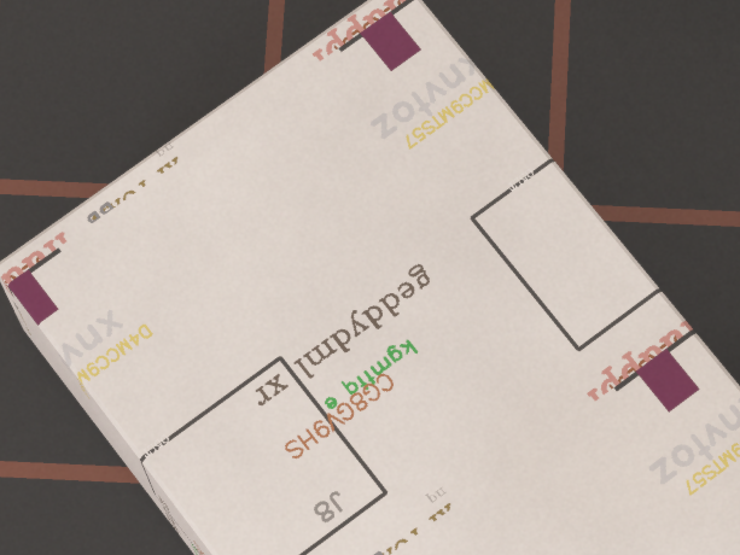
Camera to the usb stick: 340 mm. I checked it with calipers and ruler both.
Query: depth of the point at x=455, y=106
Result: approximately 587 mm
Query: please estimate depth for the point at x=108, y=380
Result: approximately 574 mm
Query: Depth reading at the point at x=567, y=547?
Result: approximately 562 mm
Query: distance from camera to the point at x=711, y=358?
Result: approximately 571 mm
